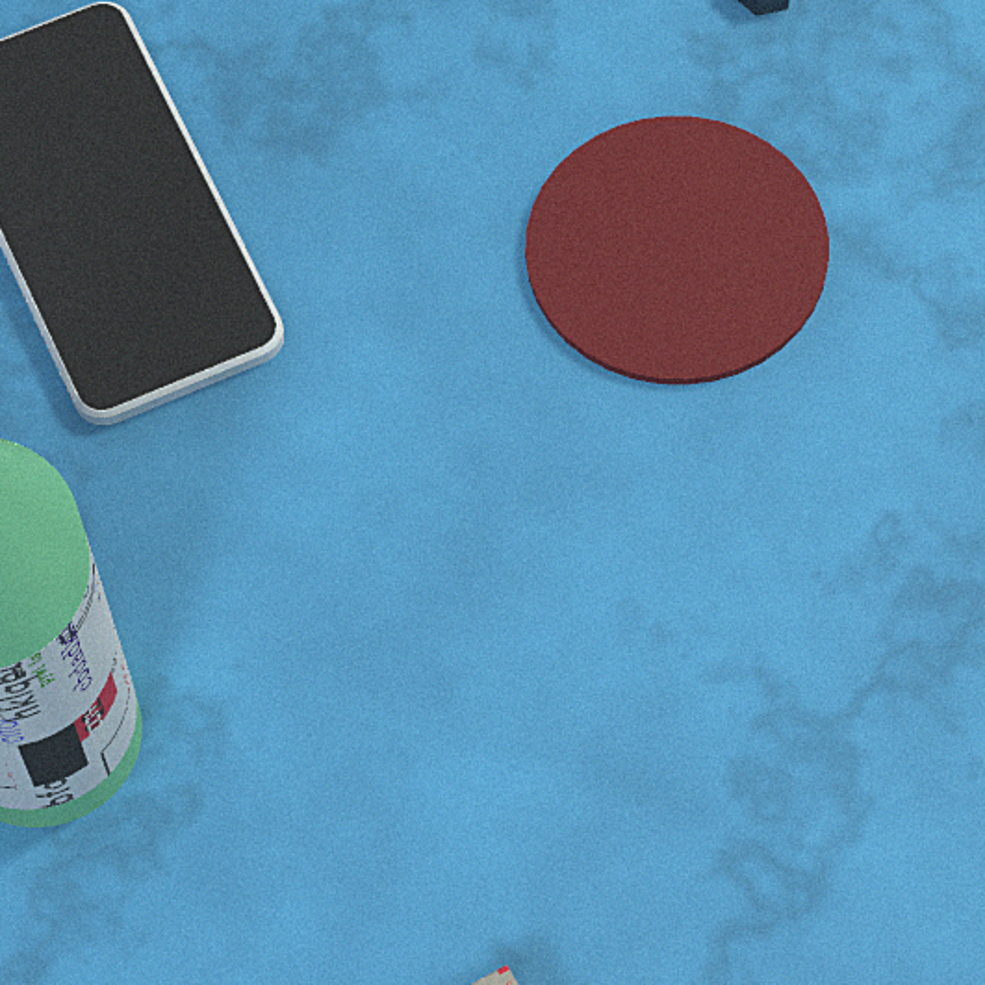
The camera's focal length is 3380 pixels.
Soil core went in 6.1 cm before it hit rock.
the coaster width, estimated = 9.8 cm
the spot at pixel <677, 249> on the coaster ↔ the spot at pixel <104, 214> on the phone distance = 18.7 cm
